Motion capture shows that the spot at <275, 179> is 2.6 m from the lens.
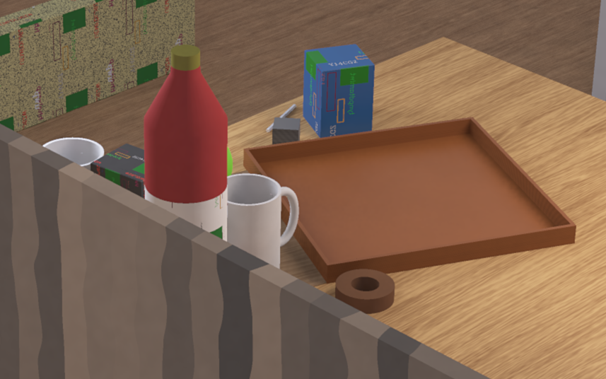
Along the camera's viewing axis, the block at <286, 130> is 2.66 m out.
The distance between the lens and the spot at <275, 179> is 2.6 m.
